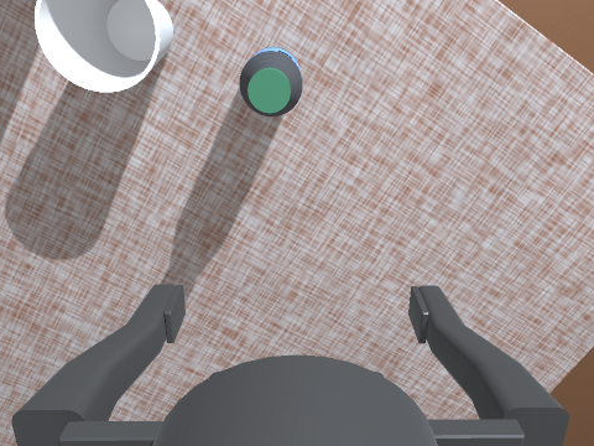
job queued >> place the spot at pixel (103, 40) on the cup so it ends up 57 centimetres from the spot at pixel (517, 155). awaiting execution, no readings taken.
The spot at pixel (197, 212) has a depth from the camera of 53.4 centimetres.
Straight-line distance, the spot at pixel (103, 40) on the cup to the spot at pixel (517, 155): 41.2 centimetres.
